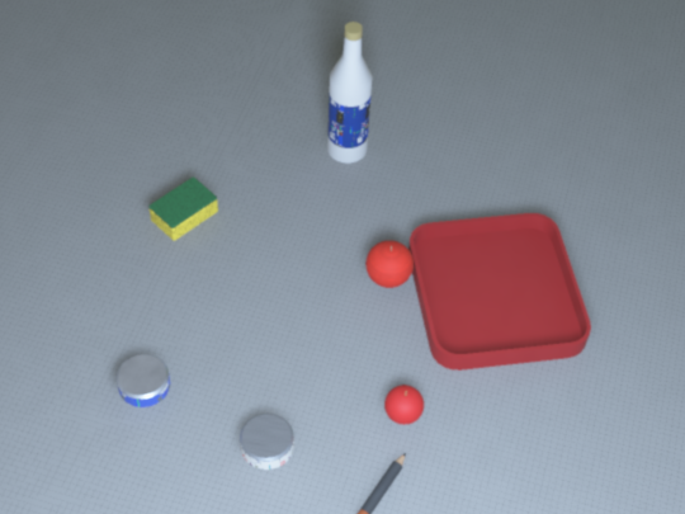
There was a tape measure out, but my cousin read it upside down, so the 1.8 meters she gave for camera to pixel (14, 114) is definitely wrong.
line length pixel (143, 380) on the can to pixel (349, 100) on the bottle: 0.62 meters
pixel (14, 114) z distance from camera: 2.28 meters
